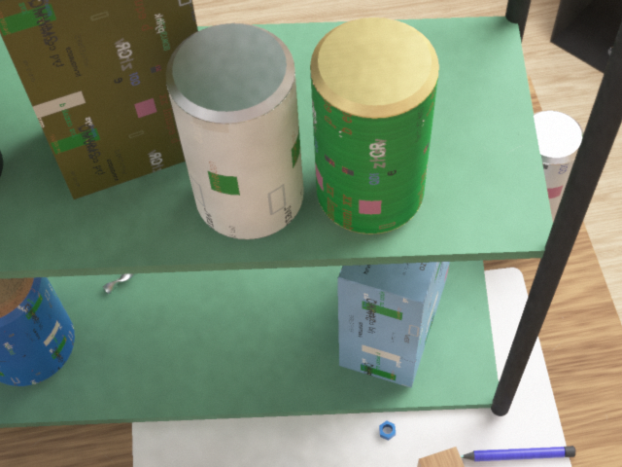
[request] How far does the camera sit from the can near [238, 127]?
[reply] Along the camera's viewing axis, the can near [238, 127] is 493 millimetres out.
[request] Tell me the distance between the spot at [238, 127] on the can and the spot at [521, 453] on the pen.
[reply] A string stretched from the spot at [238, 127] on the can to the spot at [521, 453] on the pen would measure 414 millimetres.
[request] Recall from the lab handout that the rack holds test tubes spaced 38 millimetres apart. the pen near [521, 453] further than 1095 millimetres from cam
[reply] no
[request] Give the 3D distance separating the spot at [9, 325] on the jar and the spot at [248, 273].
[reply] Measured in 3D, the distance from the spot at [9, 325] on the jar to the spot at [248, 273] is 218 millimetres.
